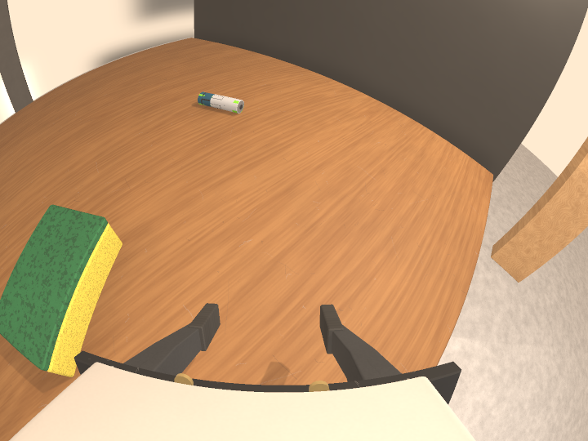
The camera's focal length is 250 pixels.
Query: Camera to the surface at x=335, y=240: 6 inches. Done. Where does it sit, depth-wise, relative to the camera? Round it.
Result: 6 inches
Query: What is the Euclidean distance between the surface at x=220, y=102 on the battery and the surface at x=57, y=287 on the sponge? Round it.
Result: ~8 inches
